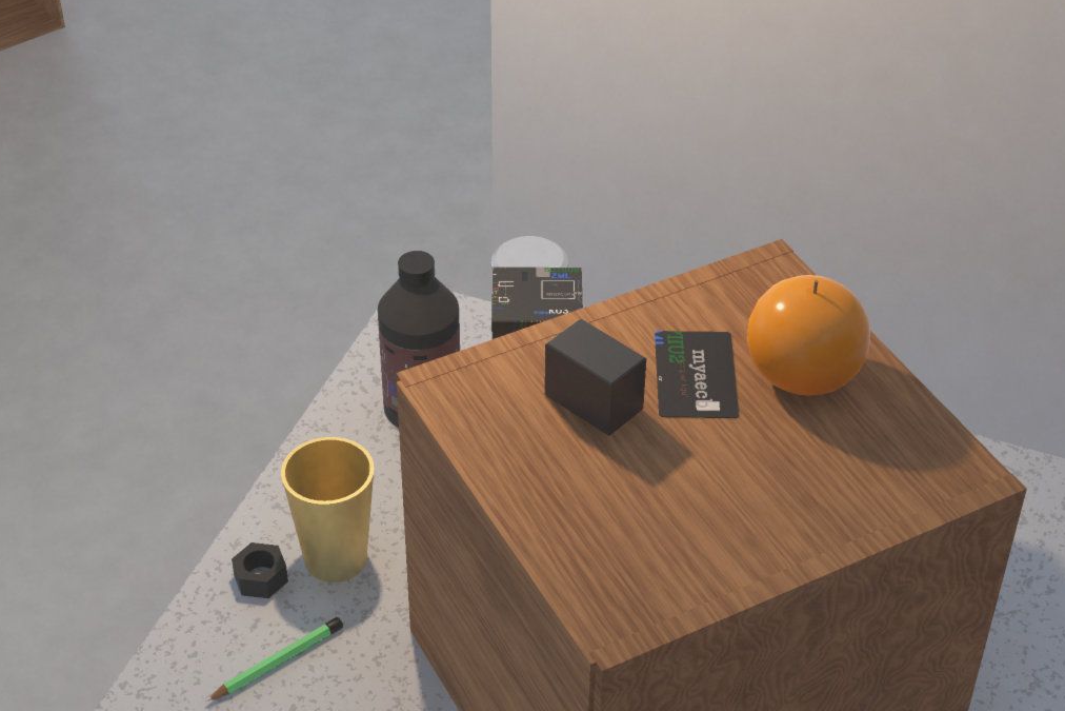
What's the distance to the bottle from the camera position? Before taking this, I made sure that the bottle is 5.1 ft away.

5.1 ft.

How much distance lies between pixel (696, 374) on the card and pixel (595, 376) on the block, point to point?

Around 0.3 ft.

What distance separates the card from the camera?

Around 4.3 ft.

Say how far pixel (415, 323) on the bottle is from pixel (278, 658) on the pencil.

Around 1 ft.

